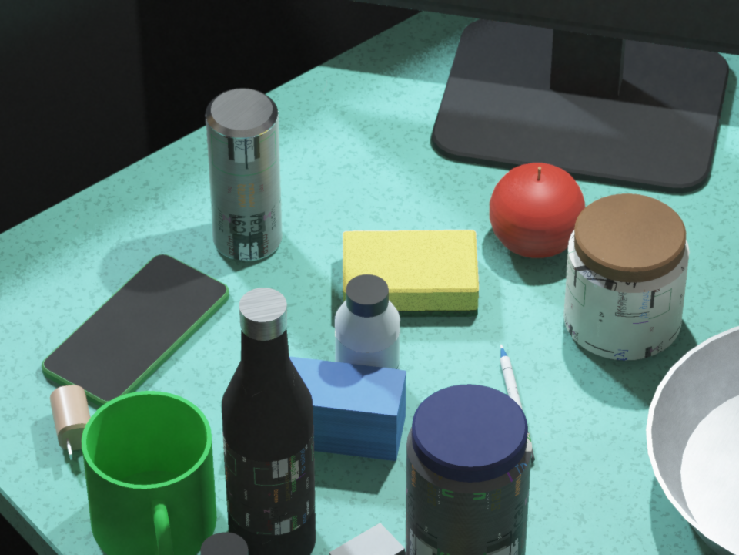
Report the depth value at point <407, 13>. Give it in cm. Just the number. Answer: 252
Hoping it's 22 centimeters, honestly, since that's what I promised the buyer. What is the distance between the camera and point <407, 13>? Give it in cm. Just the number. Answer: 252
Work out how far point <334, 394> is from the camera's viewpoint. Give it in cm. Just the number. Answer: 194
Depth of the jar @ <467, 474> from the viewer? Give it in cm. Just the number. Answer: 176
